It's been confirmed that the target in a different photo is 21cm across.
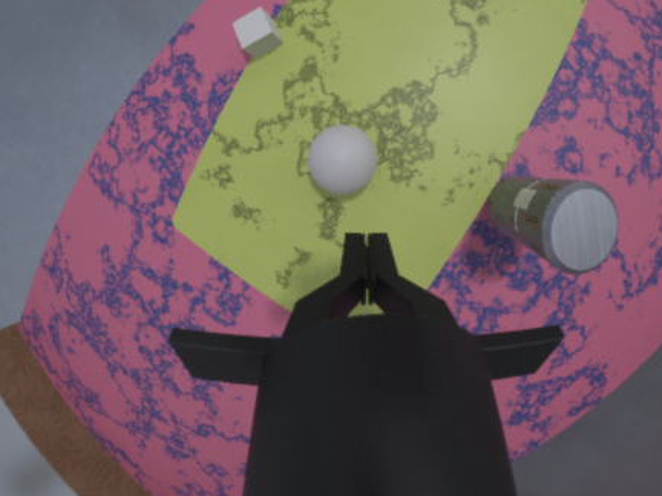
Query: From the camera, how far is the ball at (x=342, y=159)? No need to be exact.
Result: Close to 25cm.
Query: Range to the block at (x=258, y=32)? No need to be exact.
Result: That's 26cm.
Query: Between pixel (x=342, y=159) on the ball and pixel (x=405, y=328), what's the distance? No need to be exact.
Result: My estimate is 19cm.
